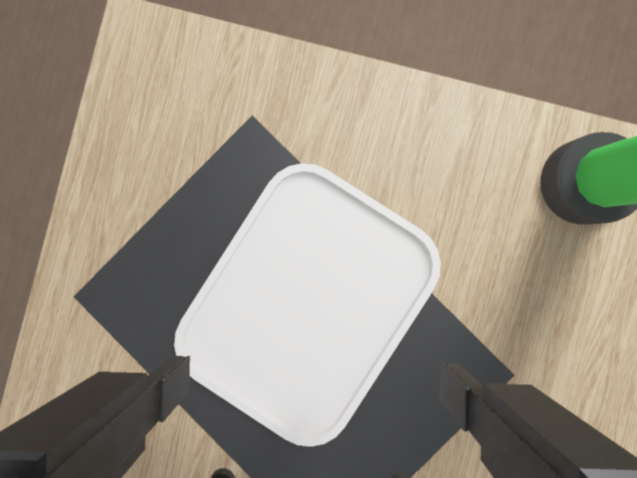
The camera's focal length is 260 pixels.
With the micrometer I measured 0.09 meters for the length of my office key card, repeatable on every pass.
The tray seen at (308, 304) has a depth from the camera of 0.27 meters.
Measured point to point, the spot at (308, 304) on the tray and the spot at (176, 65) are 0.29 meters apart.
